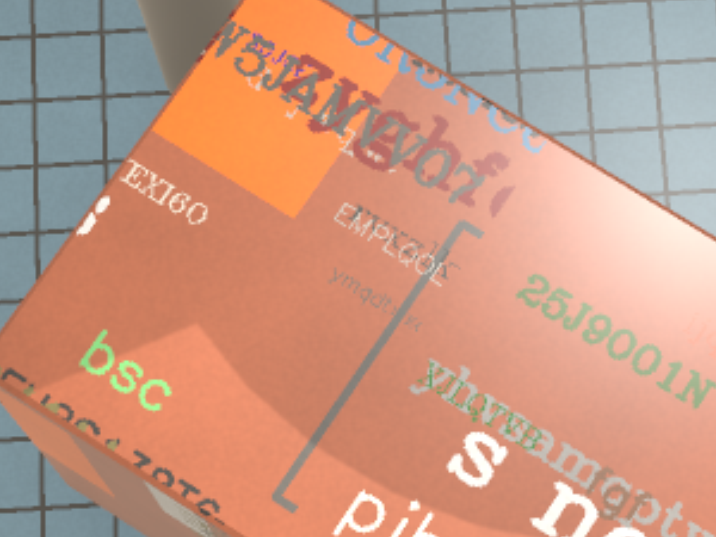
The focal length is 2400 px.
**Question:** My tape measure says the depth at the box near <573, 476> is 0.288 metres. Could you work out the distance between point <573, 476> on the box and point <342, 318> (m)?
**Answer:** 0.034 metres

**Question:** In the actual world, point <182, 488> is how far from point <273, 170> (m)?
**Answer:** 0.042 metres

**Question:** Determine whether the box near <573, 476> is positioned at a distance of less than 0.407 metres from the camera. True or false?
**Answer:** true

